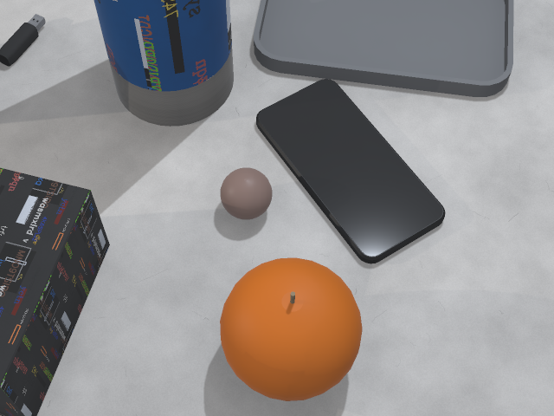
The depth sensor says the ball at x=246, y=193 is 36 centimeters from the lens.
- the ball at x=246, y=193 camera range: 36 centimeters.
